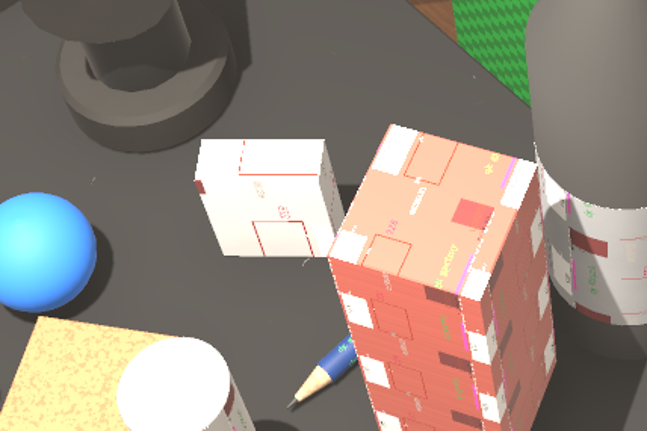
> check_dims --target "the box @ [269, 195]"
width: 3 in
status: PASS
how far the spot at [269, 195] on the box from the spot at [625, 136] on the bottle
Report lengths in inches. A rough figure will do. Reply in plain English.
Straight line: 10 in.
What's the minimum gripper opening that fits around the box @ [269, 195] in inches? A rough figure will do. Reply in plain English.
3 in wide.
